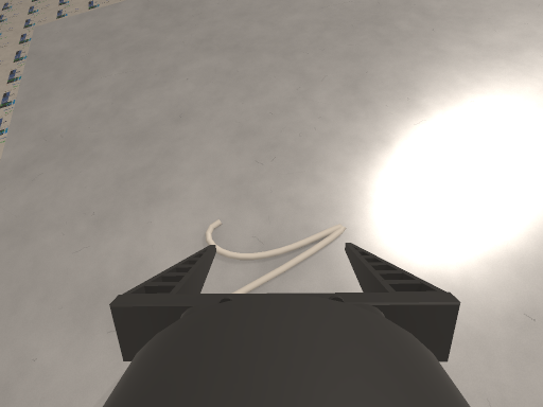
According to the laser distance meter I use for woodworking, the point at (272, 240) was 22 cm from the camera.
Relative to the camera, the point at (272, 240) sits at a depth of 22 cm.
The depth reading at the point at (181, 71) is 36.2 cm.
